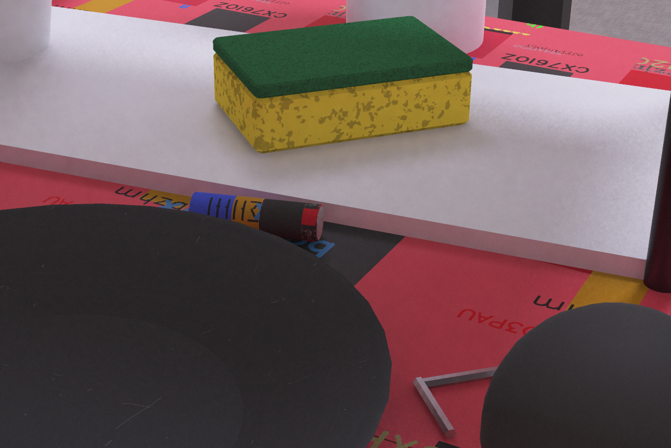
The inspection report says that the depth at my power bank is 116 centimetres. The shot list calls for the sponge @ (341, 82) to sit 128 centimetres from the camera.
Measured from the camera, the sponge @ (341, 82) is 52 centimetres away.
